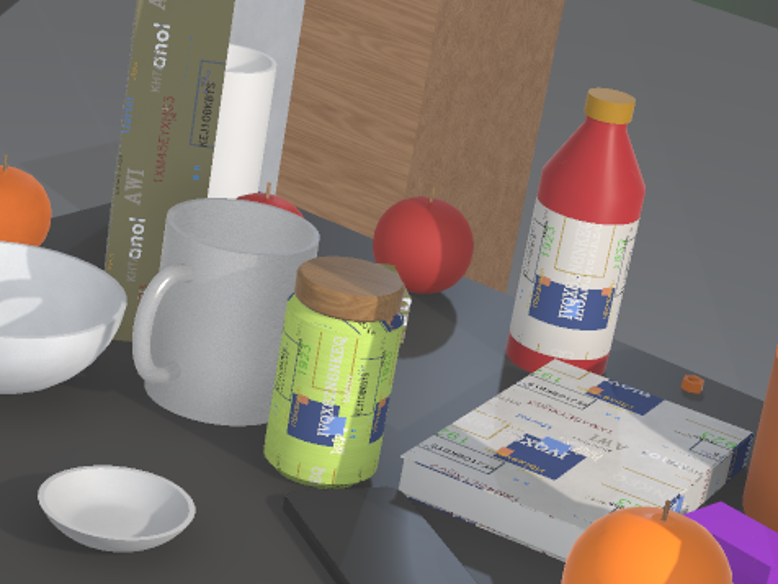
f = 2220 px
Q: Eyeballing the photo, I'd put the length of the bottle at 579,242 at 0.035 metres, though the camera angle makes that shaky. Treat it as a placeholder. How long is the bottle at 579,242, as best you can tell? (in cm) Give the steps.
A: Depth ≈ 138.3 cm
Opposite edges: (556, 357), (613, 90)
Apparent size = √((613 - 556)² + (357 - 90)²) = 273 px
Actual size = depth × apparent size / focal length = 138.3 × 273 / 2220 = 17.0 cm
